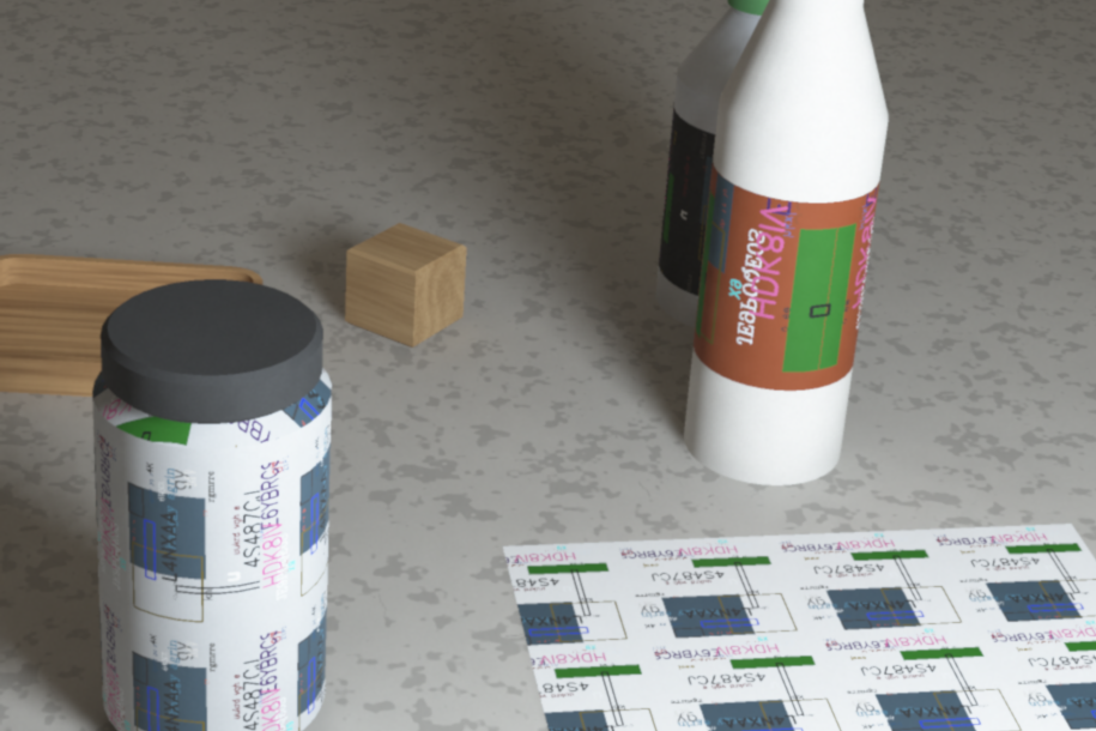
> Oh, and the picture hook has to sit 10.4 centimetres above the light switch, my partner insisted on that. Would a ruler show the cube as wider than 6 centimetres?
No.
